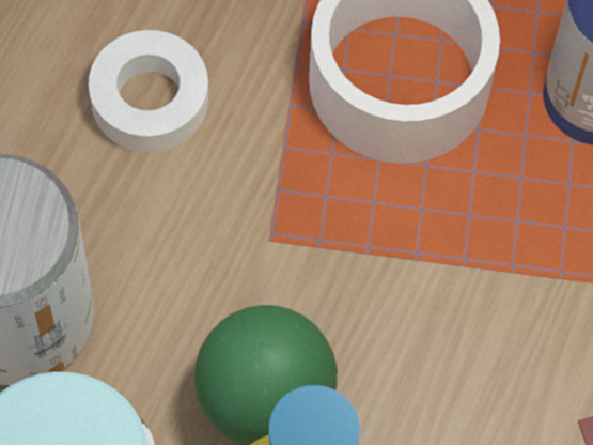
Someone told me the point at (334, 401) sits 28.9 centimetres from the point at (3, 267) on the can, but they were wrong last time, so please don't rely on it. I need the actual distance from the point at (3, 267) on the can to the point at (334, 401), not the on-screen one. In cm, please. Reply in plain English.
~26.6 centimetres
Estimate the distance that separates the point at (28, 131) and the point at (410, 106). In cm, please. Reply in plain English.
It comes to 19.6 centimetres.
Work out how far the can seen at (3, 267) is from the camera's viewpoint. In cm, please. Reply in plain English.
The depth is 93.4 centimetres.
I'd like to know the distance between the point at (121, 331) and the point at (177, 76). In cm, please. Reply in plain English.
They're about 13.5 centimetres apart.
